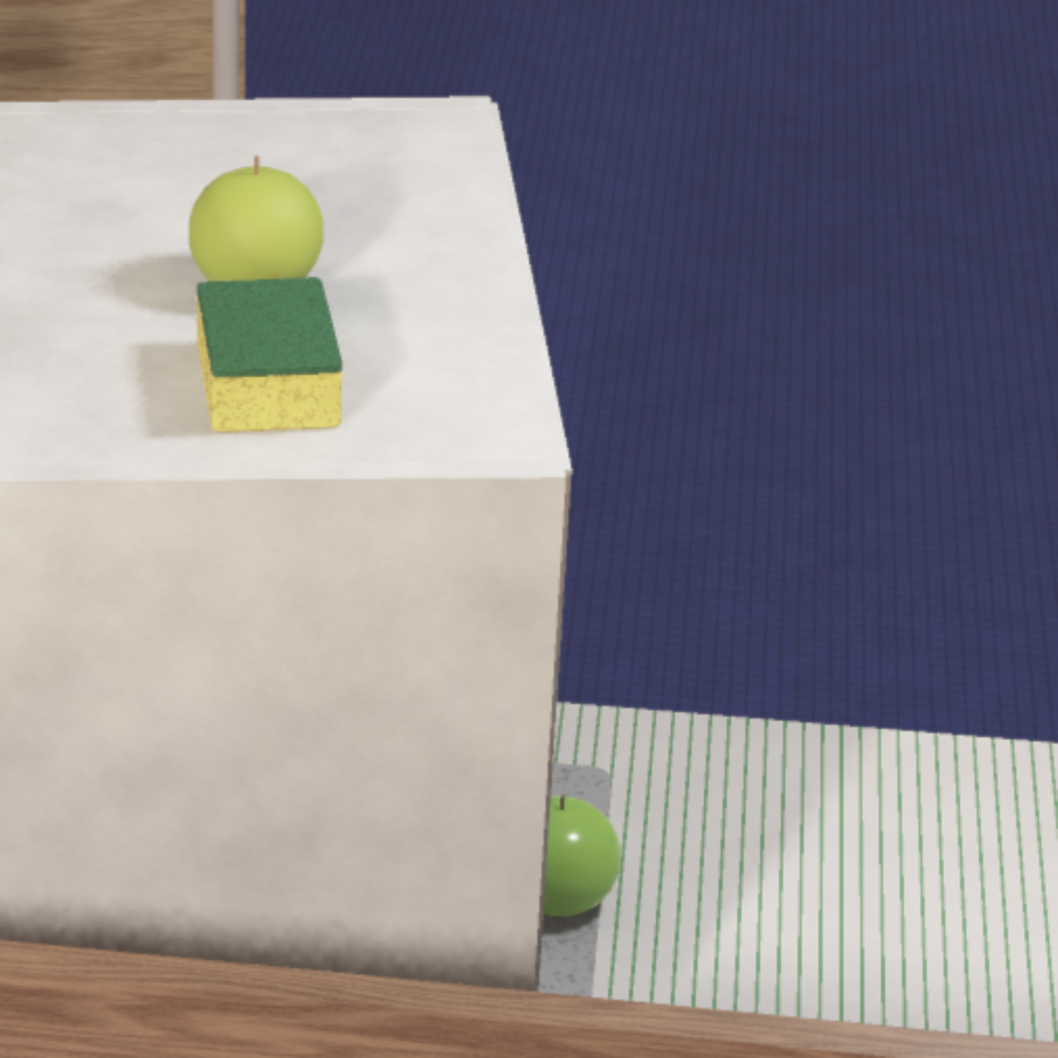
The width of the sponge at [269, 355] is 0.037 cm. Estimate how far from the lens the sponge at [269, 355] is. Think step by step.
0.037 cm can't be right, so I'll go by the picture.
Physical span ≈ 6.8 cm
Endpoints: (201, 357), (338, 351)
Span in the image = √((338 − 201)² + (357 − 351)²) = 137 px
Focal length ≈ 3450 px
Distance = focal length × physical span / span in the image = 3450 × 6.8 / 137 = 171.2 cm
